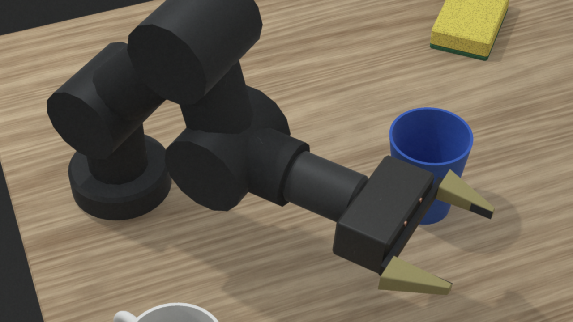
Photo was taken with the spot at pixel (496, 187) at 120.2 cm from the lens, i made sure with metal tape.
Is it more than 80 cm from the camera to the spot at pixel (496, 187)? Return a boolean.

True

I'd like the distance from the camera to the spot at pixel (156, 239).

About 114.8 cm

